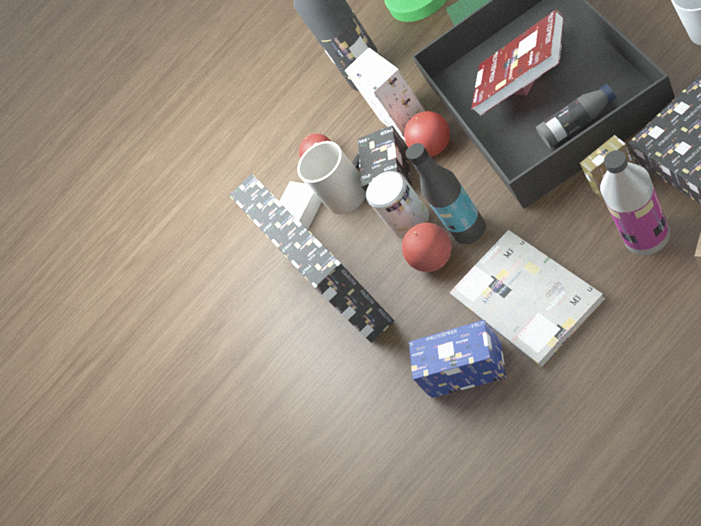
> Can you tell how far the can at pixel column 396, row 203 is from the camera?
Depth: 156 centimetres.
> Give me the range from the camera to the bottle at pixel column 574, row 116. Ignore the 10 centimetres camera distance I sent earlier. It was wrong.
Depth: 155 centimetres.
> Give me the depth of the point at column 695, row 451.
The point at column 695, row 451 sits about 123 centimetres away.
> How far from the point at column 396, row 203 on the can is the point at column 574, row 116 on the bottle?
That's roughly 33 centimetres.
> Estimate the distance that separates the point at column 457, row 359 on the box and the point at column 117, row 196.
That's roughly 104 centimetres.
